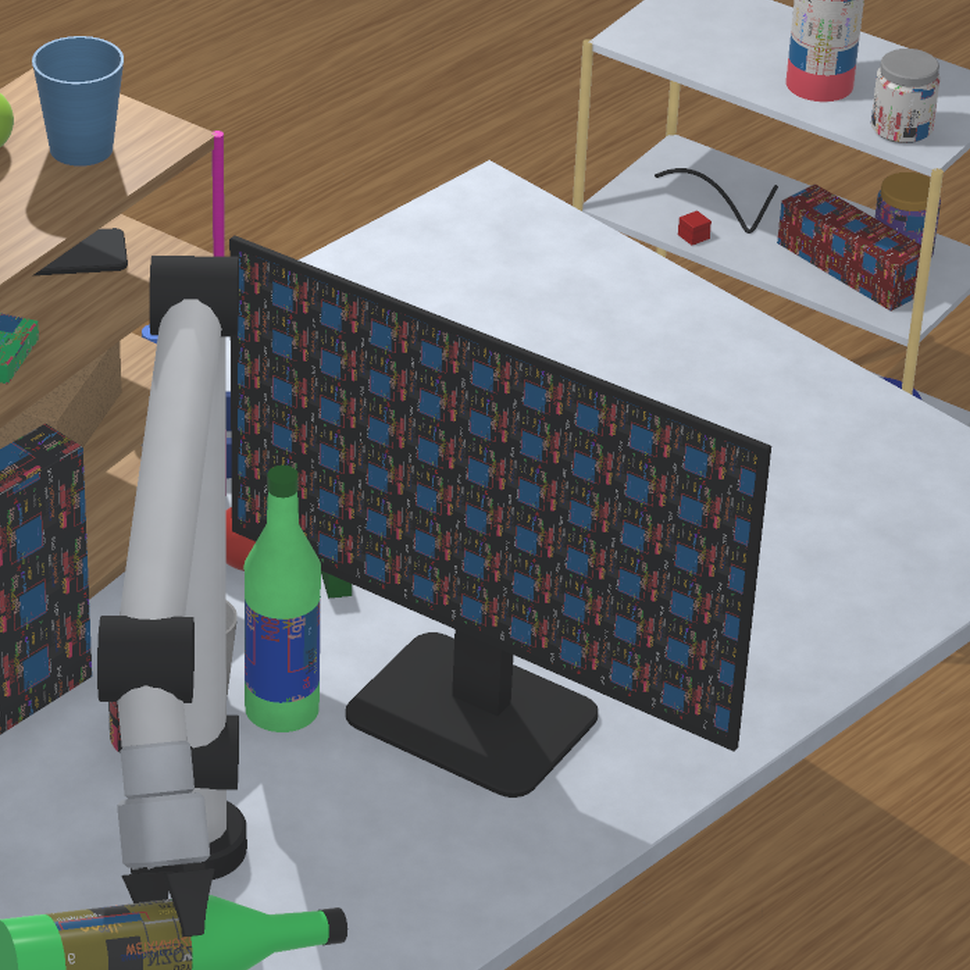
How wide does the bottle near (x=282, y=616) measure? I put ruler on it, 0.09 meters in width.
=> 0.09 meters.
